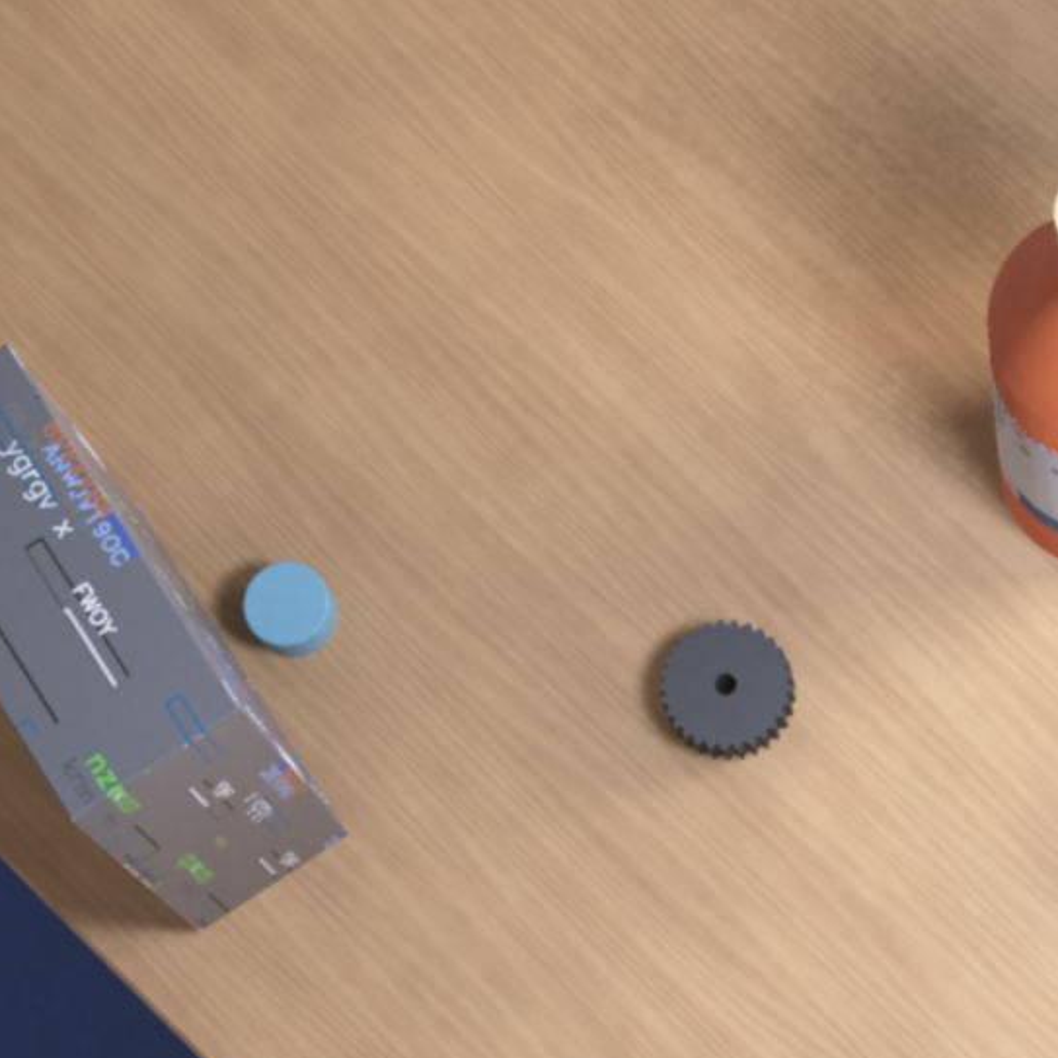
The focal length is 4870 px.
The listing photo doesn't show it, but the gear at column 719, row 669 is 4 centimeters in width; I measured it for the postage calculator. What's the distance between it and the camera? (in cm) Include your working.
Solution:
Physical span = 4.0 cm (your figure)
Edges: (661, 699), (794, 680)
Apparent span = √((794 − 661)² + (699 − 680)²) = 134 px
Depth = focal length × physical span ÷ apparent span = 4870 × 4.0 ÷ 134 = 145.4 cm
